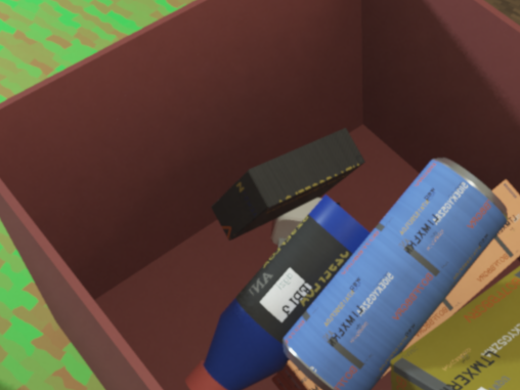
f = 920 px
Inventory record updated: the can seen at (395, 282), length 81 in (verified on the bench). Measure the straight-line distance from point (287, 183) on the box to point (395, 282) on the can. 6 in.
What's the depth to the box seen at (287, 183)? 23.5 in.
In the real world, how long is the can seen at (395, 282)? That 81 in doesn't fit this picture. I'd estimate 5.2 in.
